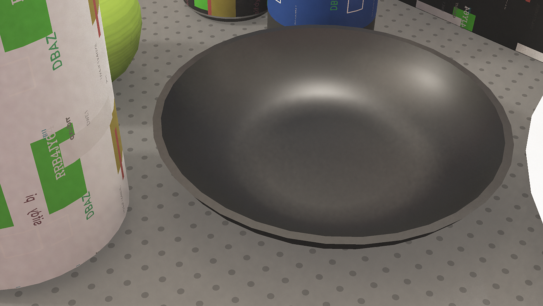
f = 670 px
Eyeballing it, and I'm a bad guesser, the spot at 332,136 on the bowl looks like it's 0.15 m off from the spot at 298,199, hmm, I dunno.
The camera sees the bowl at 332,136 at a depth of 0.27 m.
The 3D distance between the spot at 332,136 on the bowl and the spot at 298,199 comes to 0.04 m.
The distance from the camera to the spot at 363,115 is 0.28 m.
